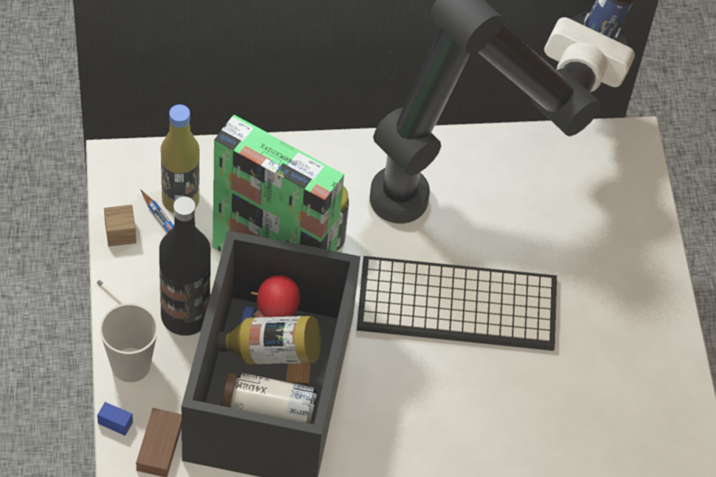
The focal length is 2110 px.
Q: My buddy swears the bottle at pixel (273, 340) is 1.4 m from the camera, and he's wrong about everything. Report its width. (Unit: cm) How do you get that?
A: Distance from the camera: about 308.8 cm
Edge pixels: (268, 317), (269, 363)
Span in pixels = sqrt((269 - 268)^2 + (363 - 317)^2) = 46 px
True span = distance from the camera * span in pixels / focal length = 308.8 * 46 / 2110 = 6.7 cm
